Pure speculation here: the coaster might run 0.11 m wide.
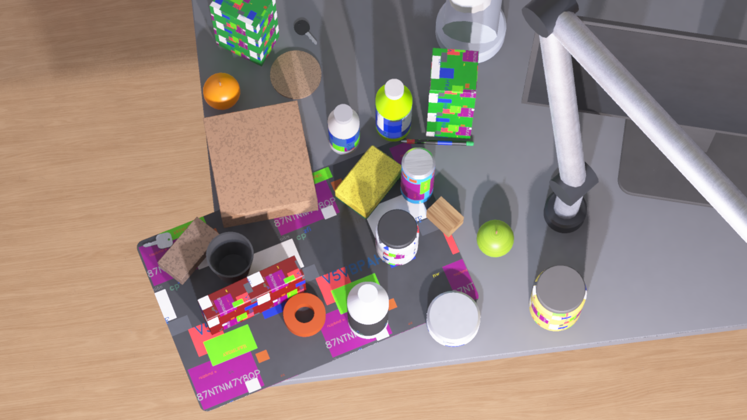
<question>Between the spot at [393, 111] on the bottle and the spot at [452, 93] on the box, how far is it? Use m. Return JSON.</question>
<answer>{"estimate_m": 0.12}</answer>
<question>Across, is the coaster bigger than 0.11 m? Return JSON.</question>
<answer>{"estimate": false}</answer>
